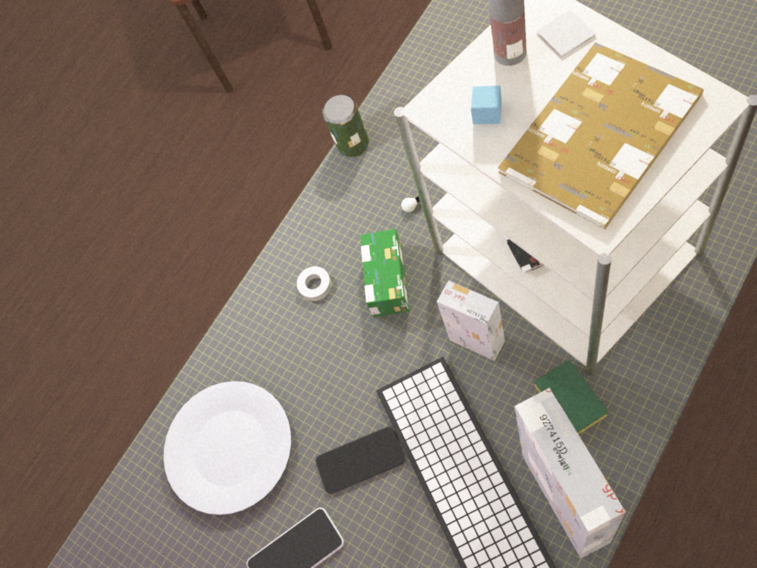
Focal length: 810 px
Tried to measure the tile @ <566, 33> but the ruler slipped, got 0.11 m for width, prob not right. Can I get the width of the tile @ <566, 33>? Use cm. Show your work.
Distance from the camera ≈ 110.7 cm
Opposite edges: (548, 44), (583, 22)
Apparent span = √((583 - 548)² + (44 - 22)²) = 41 px
Physical span = distance from the camera × apparent span / focal length = 110.7 × 41 / 810 = 5.6 cm
